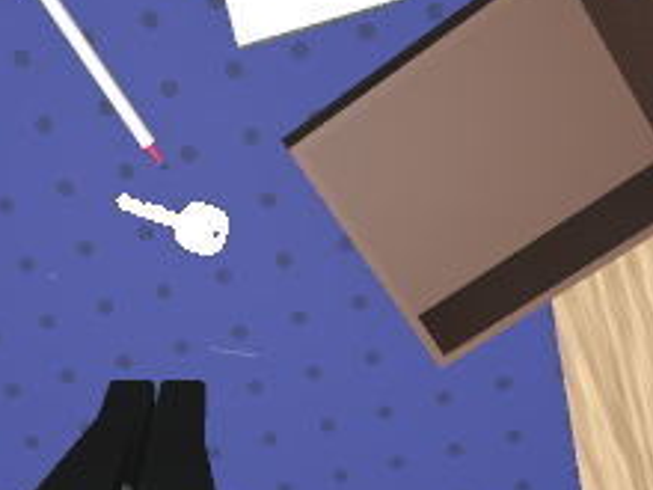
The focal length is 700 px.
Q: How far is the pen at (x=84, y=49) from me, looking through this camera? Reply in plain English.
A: The camera is separated from the pen at (x=84, y=49) by 32.4 centimeters.
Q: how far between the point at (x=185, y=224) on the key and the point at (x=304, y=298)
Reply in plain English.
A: Taking depth into account, the point at (x=185, y=224) on the key and the point at (x=304, y=298) are 7.3 centimeters apart.
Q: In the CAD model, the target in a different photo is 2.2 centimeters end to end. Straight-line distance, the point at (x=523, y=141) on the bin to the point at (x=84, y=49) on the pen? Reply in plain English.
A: Straight-line distance, the point at (x=523, y=141) on the bin to the point at (x=84, y=49) on the pen: 21.5 centimeters.
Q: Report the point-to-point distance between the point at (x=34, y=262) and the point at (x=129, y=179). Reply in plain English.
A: Measured point to point, the point at (x=34, y=262) and the point at (x=129, y=179) are 6.7 centimeters apart.
